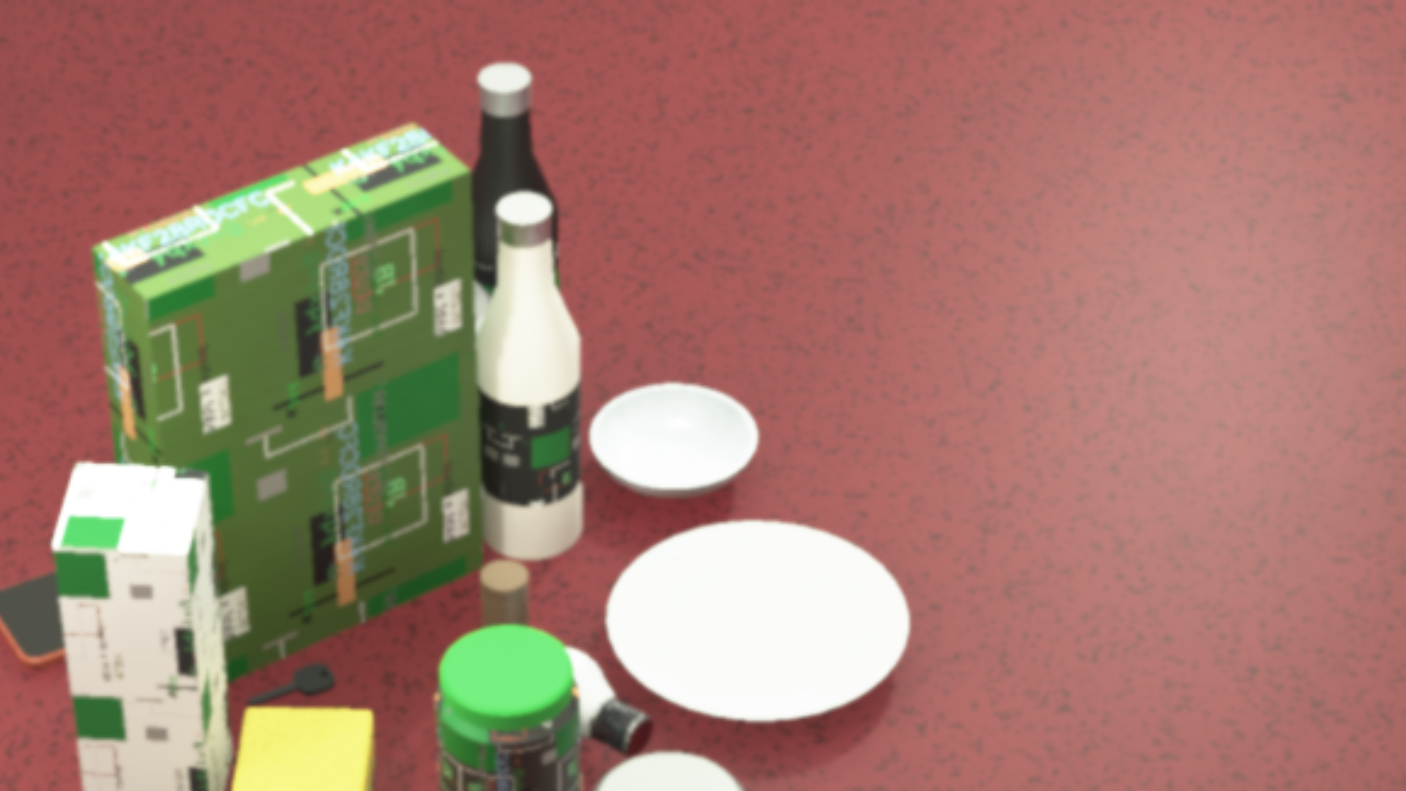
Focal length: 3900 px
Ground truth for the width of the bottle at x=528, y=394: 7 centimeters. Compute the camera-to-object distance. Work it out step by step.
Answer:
Real size = 7.0 cm (from the question)
Edge pixels: (479, 376), (579, 376)
Apparent size = 579 − 479 = 100 px
Depth = focal length × real size ÷ apparent size = 3900 × 7.0 ÷ 100 = 273.0 cm
